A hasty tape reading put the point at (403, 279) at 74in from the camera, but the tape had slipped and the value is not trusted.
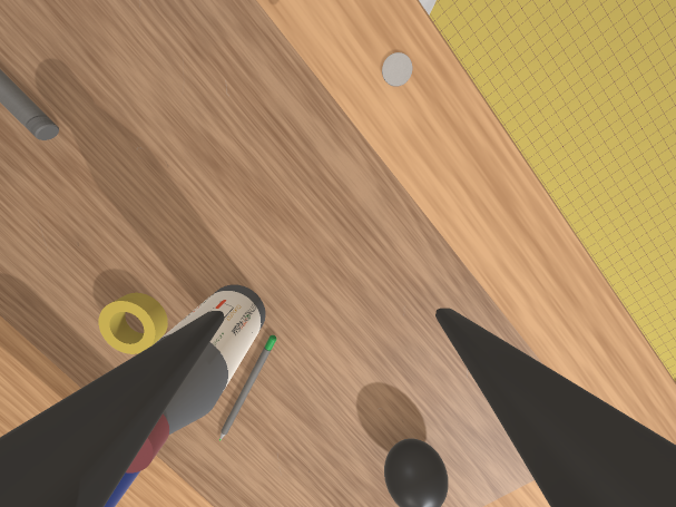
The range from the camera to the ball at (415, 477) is 10.2in.
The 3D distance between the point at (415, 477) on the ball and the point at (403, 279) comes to 6.6in.
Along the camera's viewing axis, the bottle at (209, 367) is 7.1in out.
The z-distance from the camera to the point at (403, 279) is 10.4in.
